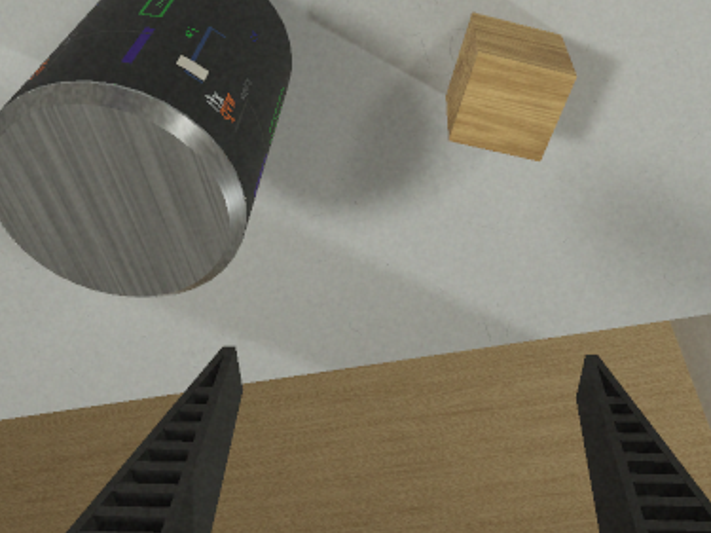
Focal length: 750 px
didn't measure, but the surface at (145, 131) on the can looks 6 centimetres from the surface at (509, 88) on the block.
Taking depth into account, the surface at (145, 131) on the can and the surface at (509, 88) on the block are 13 centimetres apart.
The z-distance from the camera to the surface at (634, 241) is 35 centimetres.
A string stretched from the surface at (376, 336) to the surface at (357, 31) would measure 17 centimetres.
